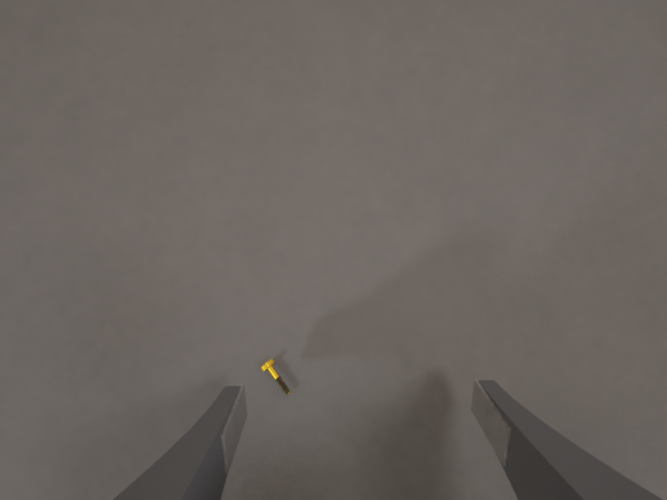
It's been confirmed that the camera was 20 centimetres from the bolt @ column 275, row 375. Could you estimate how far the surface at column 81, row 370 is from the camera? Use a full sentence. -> The camera sees the surface at column 81, row 370 at a depth of 21.5 centimetres.
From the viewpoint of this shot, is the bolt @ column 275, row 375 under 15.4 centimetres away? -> No.
